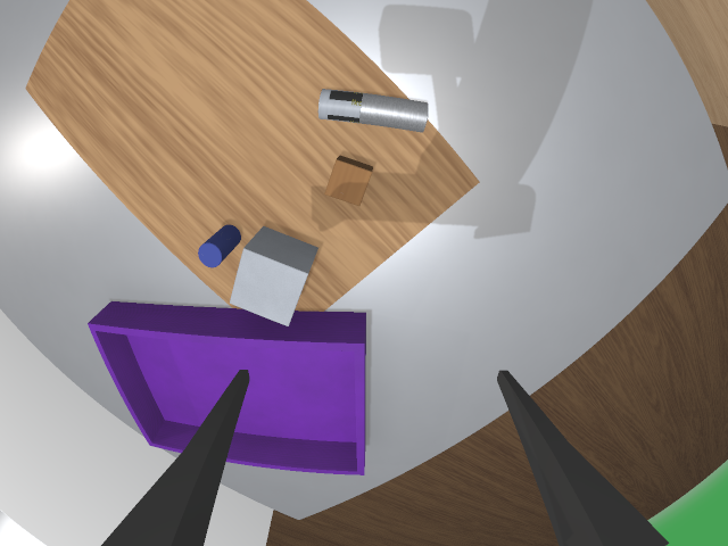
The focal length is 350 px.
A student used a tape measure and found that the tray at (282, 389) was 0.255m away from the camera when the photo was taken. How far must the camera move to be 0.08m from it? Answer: That comes to 0.175m.
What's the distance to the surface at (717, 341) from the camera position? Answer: The depth is 0.87m.
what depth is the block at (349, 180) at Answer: The camera is 0.169m from the block at (349, 180).
